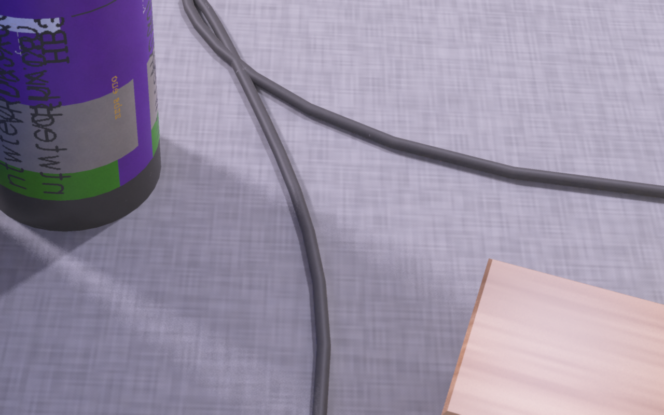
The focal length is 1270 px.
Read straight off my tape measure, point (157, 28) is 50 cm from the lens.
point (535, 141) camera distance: 46.7 cm.
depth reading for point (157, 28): 50 cm.
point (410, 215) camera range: 43.8 cm.
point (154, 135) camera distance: 42.5 cm.
